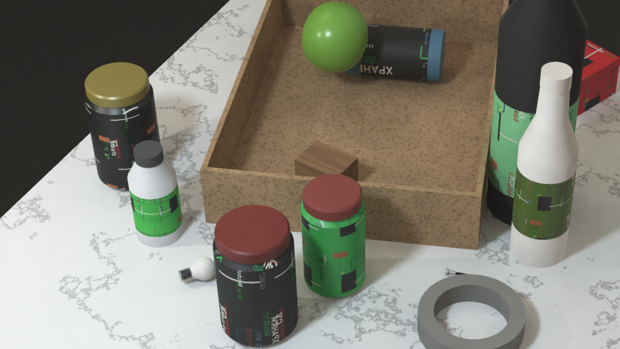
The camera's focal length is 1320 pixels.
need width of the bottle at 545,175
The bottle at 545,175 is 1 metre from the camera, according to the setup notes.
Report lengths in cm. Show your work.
Distance = 100.0 cm (from the question)
Edge pixels: (517, 161), (576, 168)
Apparent span = √((576 - 517)² + (168 - 161)²) = 59 px
Real span = distance · apparent span / focal length = 100.0 · 59 / 1320 = 4.5 cm
